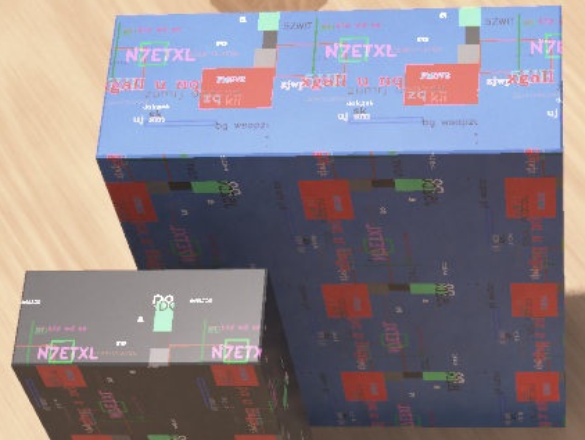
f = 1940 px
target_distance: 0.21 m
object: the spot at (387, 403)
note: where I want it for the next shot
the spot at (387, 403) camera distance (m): 0.788
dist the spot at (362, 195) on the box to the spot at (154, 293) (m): 0.078
